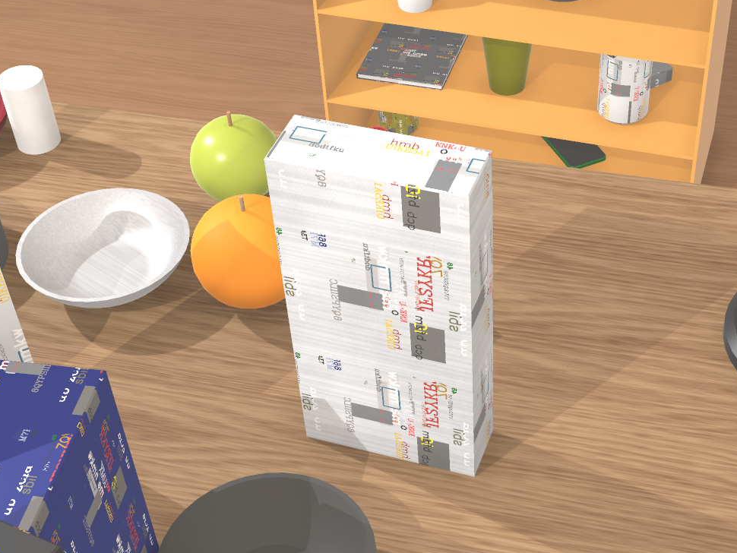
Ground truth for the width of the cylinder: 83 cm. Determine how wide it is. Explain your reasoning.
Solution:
83 cm can't be right, so I'll go by the picture.
Depth ≈ 91.3 cm
Endpoints: (8, 116), (50, 103)
Span in pixels = √((50 − 8)² + (116 − 103)²) = 44 px
Focal length ≈ 1340 px
Real span = depth × span in pixels ÷ focal length = 91.3 × 44 ÷ 1340 = 3.0 cm
